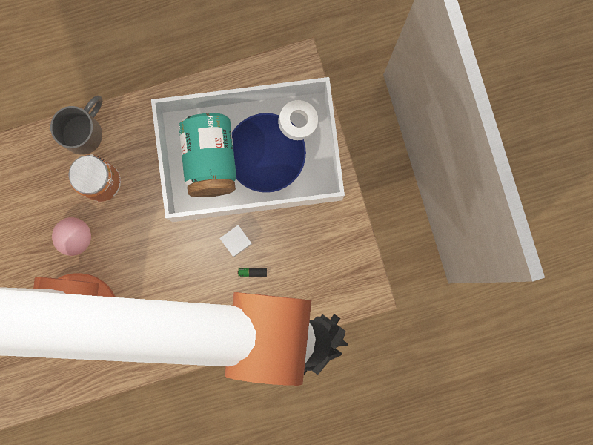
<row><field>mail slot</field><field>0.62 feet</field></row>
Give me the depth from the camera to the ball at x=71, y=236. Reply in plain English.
6.9 feet from the camera.
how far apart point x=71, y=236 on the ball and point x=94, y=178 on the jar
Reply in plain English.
About 0.4 feet apart.
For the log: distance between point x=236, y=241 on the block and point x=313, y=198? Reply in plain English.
About 0.6 feet.
